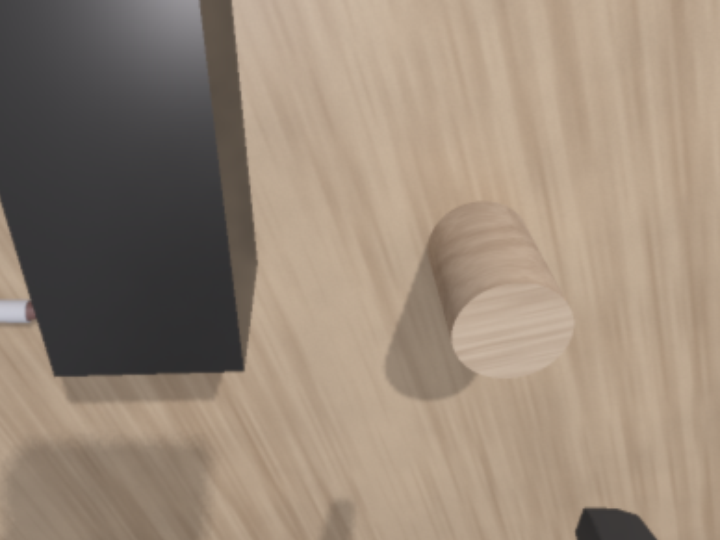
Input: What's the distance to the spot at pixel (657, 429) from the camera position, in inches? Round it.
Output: 11 inches
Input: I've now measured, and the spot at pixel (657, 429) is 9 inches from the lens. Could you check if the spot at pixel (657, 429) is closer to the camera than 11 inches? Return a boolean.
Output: True
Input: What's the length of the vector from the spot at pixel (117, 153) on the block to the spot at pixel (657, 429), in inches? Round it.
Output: 7 inches
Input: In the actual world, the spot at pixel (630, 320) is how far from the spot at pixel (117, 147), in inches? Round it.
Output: 6 inches
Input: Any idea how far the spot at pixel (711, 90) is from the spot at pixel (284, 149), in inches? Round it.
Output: 4 inches
